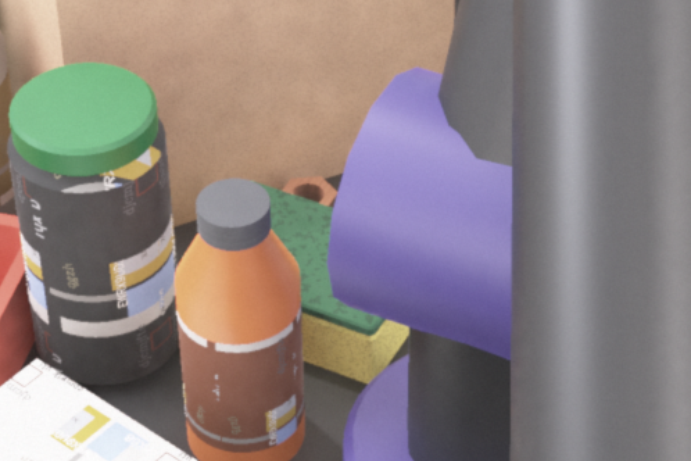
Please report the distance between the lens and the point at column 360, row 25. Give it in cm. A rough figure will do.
104 cm
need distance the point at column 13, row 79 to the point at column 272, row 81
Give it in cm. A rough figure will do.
14 cm
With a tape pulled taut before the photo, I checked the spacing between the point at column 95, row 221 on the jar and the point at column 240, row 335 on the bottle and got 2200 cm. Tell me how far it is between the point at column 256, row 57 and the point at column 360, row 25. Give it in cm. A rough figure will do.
5 cm
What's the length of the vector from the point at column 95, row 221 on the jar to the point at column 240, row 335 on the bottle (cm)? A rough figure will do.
Roughly 8 cm. The 2200 cm figure must have the wrong number or unit.
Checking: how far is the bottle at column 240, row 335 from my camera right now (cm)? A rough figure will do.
88 cm
